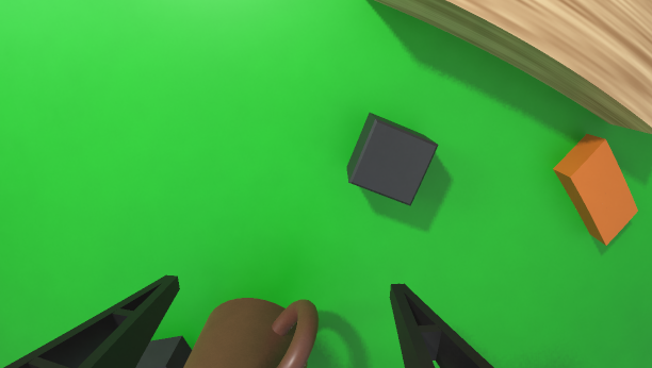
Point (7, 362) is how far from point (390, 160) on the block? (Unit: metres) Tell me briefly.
I get 0.432 m.

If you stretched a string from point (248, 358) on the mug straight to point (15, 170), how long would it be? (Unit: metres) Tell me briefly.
I'd say 0.208 m.

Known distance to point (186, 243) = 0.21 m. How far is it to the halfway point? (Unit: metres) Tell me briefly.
That would be 0.105 m.

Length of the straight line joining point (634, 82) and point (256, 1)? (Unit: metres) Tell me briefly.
I get 0.193 m.

